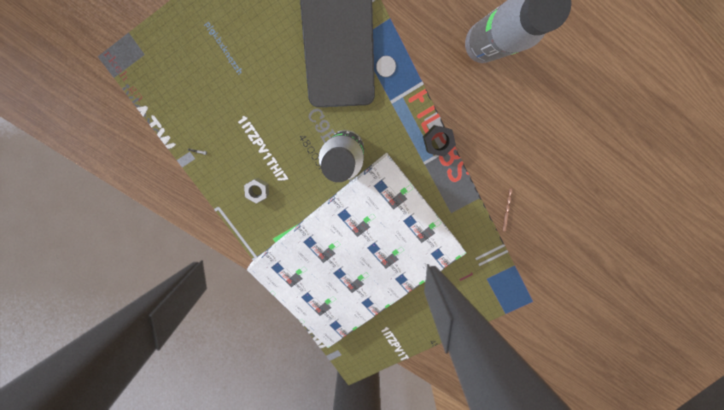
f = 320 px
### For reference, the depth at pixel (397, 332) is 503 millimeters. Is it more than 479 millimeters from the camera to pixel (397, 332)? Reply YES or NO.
YES

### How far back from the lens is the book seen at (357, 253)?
about 438 millimeters

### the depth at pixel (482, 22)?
about 325 millimeters

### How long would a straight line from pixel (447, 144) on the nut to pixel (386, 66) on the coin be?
about 120 millimeters

